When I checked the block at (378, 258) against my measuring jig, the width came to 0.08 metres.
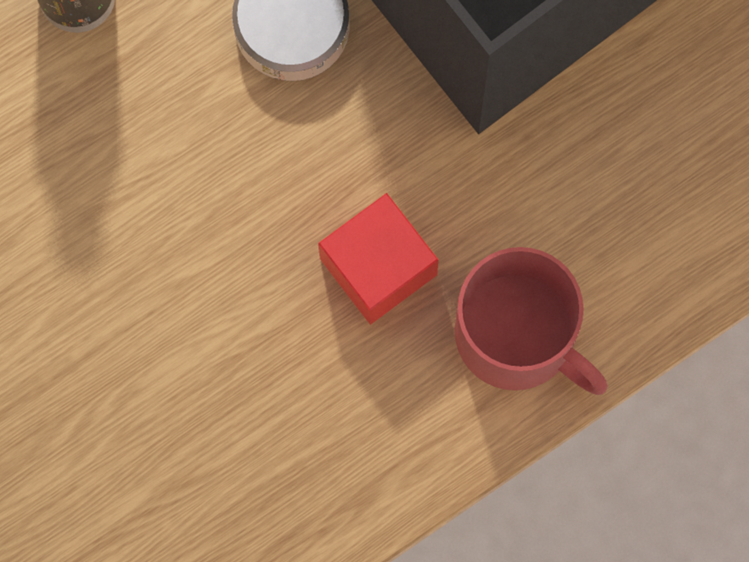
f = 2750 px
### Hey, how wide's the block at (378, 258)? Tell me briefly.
0.08 metres wide.

